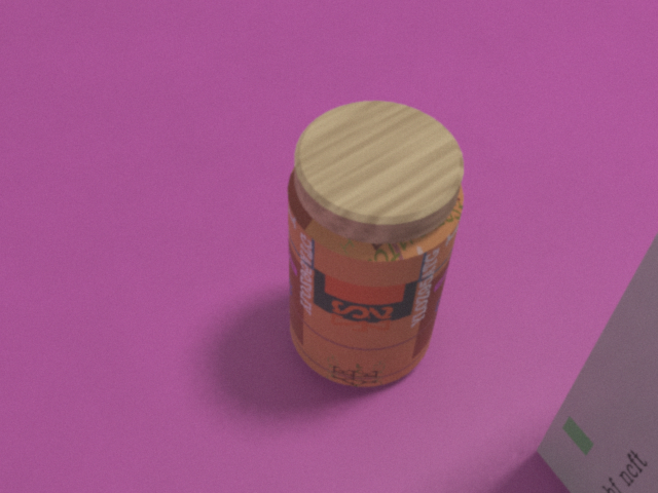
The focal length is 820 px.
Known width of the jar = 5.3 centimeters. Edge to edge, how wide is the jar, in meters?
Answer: Width-wise, the jar comes in at 0.053 m.
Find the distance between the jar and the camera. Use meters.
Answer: The distance from the camera to the jar is 0.24 m.
